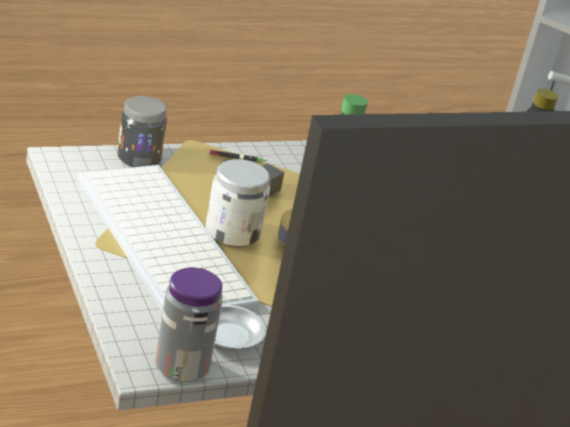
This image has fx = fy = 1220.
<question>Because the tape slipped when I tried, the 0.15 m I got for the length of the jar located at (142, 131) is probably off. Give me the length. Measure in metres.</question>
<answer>0.11 m</answer>
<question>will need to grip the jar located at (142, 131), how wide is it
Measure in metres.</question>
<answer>0.07 m</answer>
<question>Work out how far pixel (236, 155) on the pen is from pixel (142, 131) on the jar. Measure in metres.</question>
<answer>0.18 m</answer>
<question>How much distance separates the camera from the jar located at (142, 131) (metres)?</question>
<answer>1.84 m</answer>
